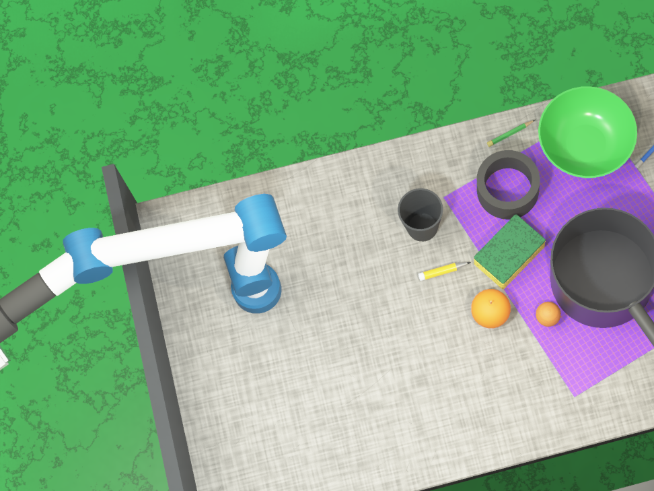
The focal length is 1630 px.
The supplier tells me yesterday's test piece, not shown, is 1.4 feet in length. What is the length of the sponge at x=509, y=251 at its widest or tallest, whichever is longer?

roughly 0.3 feet

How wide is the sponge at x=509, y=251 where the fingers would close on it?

roughly 0.2 feet

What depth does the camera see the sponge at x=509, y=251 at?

roughly 8.5 feet

